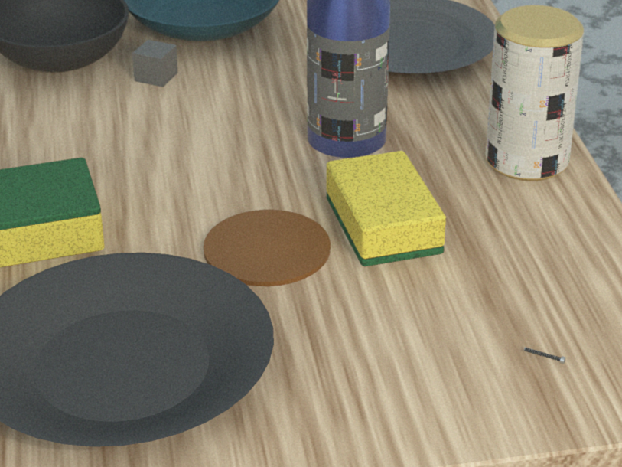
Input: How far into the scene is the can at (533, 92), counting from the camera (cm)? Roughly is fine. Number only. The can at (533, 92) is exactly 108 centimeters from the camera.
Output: 108
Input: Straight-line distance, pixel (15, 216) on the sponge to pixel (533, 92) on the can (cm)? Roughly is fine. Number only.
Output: 40
